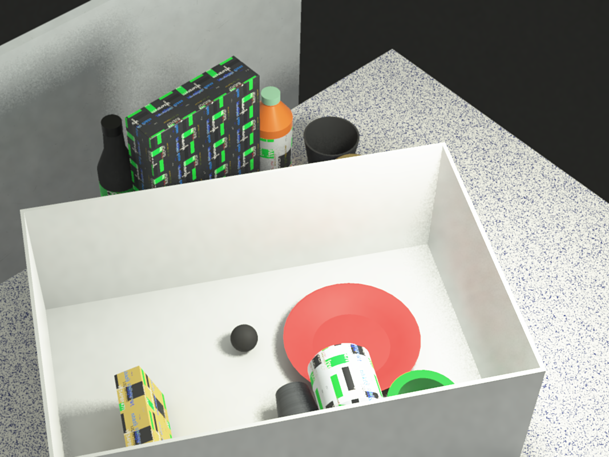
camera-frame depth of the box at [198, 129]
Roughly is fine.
6 feet.
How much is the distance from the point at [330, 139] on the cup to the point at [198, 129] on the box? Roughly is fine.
1 foot.
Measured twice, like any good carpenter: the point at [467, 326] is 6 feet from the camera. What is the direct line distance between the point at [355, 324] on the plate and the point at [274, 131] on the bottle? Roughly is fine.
1 foot.
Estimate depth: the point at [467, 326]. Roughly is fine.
6 feet.
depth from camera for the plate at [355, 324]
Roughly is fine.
6 feet.
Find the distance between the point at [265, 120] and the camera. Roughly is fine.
6 feet.
